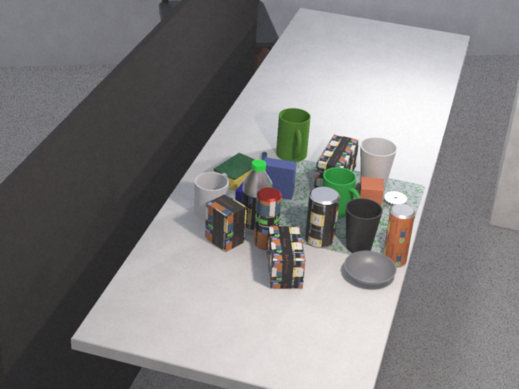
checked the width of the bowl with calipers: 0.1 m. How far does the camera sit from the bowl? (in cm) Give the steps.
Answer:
Actual size ≈ 10.0 cm (as stated)
Endpoints: (345, 268), (396, 268)
Size in the image = 396 - 345 = 51 px
Focal length ≈ 960 px
Distance from the camera = focal length · actual size / size in the image = 960 · 10.0 / 51 = 188.2 cm
